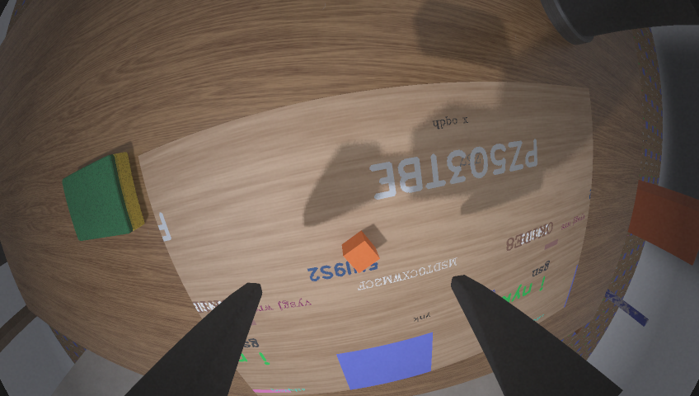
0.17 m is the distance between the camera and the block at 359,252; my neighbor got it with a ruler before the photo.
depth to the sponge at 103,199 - 0.14 m
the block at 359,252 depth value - 0.17 m
